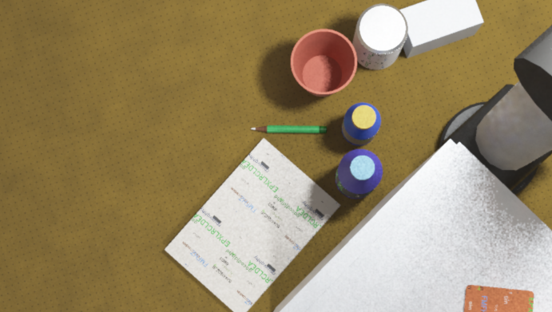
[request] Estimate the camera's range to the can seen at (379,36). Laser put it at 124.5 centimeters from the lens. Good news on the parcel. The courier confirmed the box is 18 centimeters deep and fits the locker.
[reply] 124.5 centimeters
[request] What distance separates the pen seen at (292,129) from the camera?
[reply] About 133.1 centimeters
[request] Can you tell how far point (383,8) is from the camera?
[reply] About 124.8 centimeters
